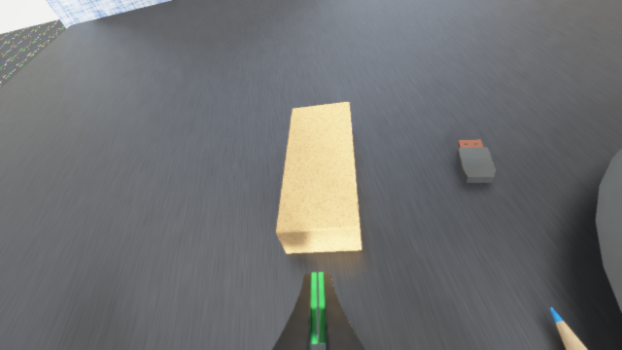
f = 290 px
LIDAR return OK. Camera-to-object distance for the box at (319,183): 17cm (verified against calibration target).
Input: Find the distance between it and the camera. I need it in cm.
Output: 17 cm
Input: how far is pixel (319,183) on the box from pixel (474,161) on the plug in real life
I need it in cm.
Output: Approximately 10 cm
